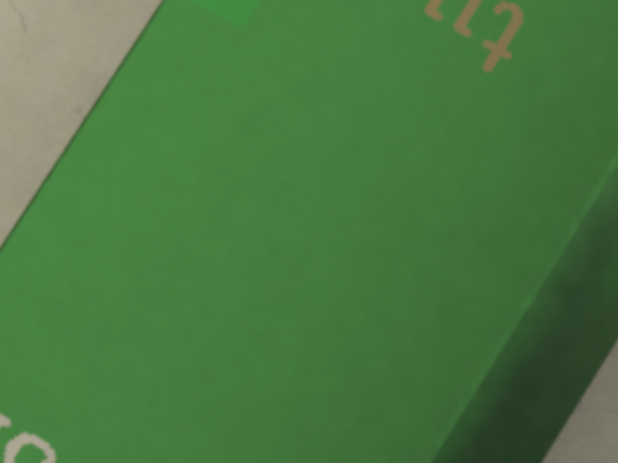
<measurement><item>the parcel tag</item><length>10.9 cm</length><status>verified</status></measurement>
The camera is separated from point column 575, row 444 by 47.7 cm.
